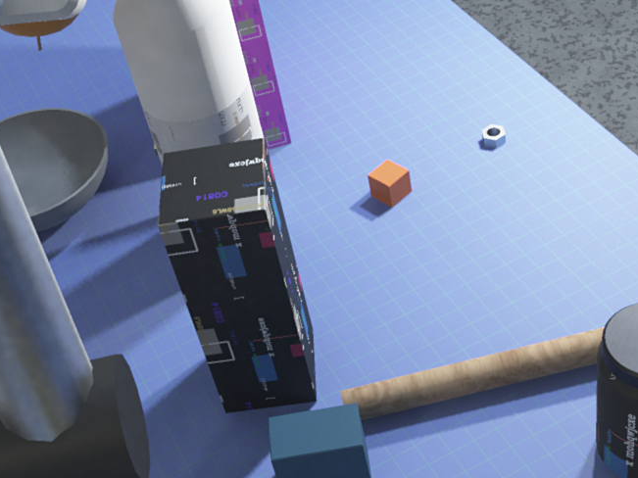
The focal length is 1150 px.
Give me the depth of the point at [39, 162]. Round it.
112 cm
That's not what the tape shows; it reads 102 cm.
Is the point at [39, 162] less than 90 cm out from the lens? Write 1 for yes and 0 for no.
0
